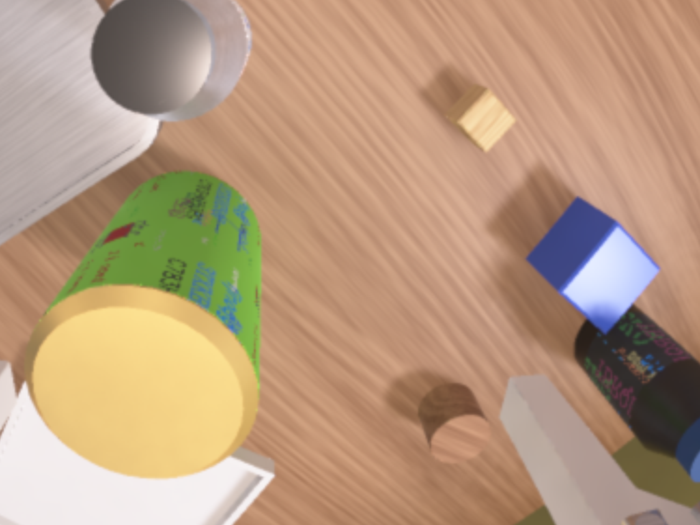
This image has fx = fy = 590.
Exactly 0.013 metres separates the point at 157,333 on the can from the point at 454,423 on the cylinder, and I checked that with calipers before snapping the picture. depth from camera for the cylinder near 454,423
~0.285 metres
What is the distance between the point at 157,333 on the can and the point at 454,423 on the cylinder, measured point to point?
0.013 metres can't be right. It looks like about 0.185 metres.
